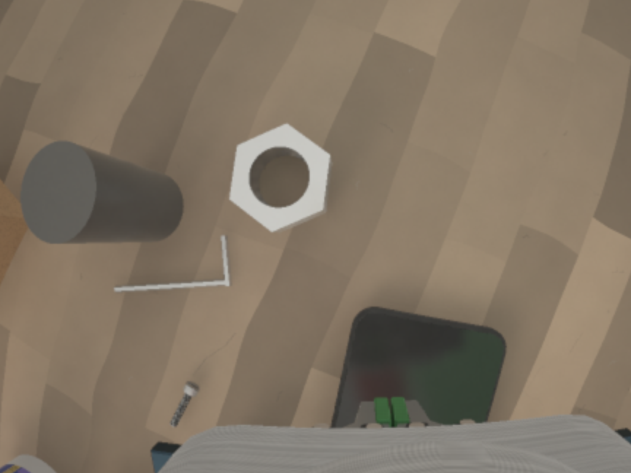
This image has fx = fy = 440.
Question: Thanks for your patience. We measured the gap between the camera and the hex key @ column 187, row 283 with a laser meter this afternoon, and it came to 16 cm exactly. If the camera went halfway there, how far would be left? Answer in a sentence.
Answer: That would be 8 cm.

